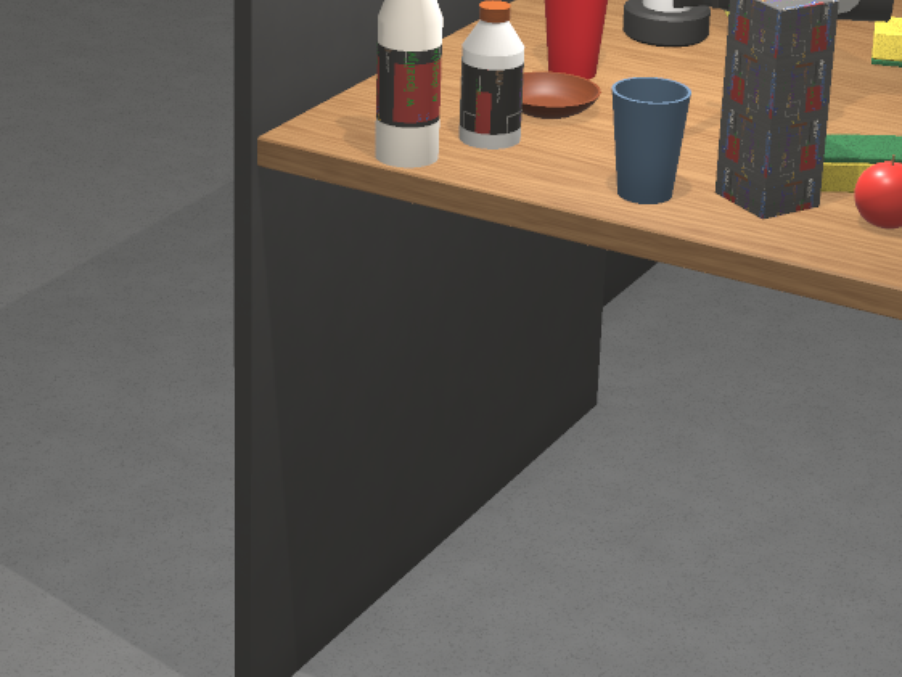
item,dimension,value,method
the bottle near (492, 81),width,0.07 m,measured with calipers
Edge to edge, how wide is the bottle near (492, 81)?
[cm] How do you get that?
Actual size ≈ 7.0 cm (your figure)
Answer: 7.0 cm
